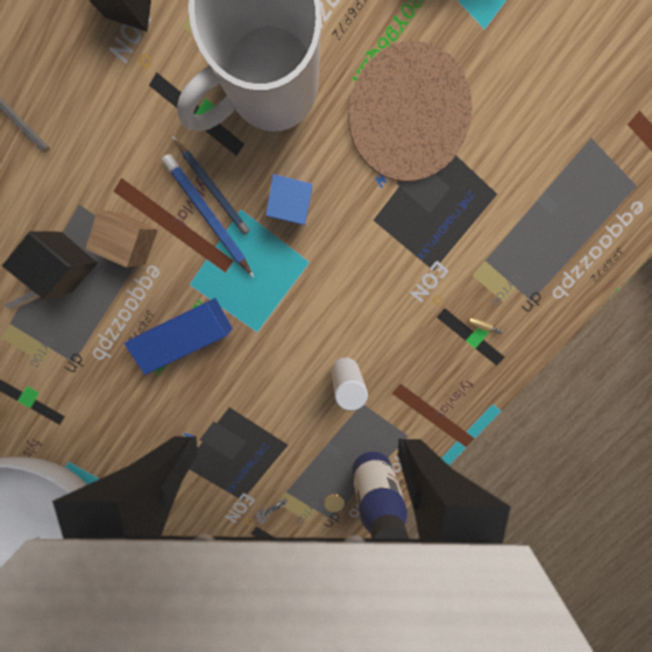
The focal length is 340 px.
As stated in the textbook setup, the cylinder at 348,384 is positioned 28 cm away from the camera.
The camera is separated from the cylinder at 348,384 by 28 cm.
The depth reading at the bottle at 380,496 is 30.1 cm.
